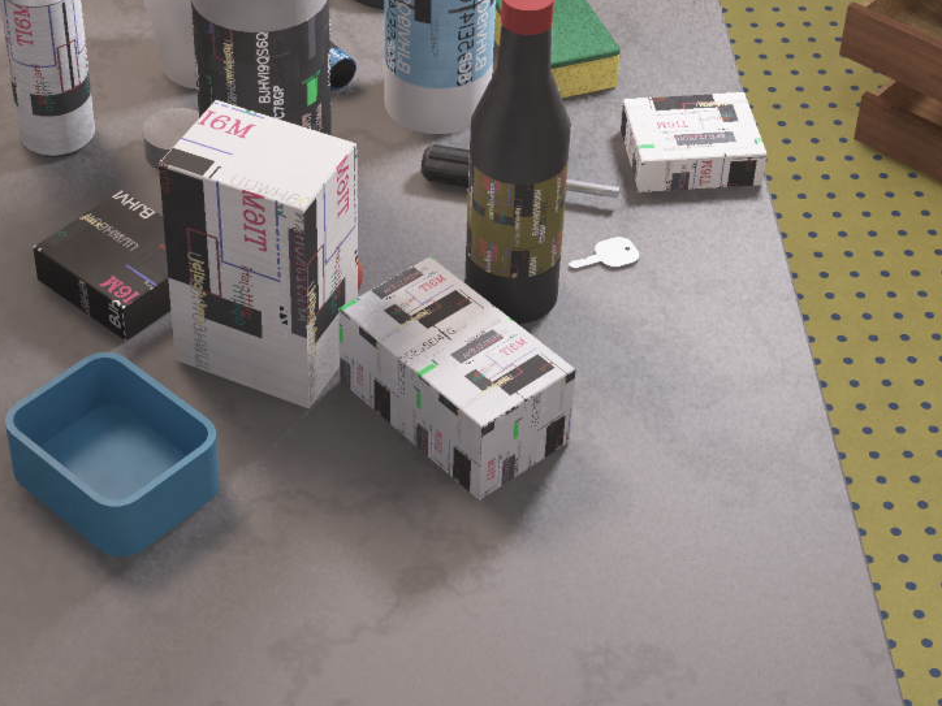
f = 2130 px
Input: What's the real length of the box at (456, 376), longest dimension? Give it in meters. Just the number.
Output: 0.15
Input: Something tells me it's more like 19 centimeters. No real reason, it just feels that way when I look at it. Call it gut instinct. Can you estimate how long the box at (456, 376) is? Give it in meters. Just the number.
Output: 0.15
